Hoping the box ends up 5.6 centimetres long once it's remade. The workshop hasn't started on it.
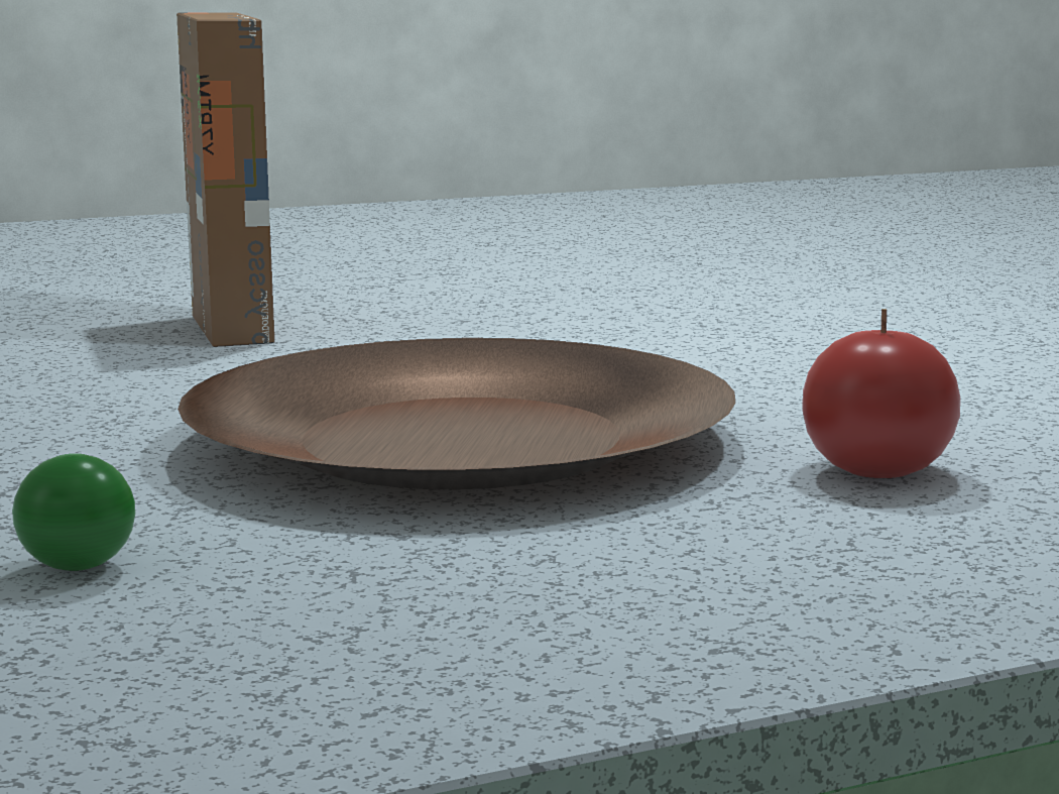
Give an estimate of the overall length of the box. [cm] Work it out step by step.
Depth ≈ 105.1 cm
Edges: (218, 12), (236, 345)
Apparent size = √((236 - 218)² + (345 - 12)²) = 333 px
Focal length ≈ 1900 px
Real size = depth × apparent size / focal length = 105.1 × 333 / 1900 = 18.4 cm
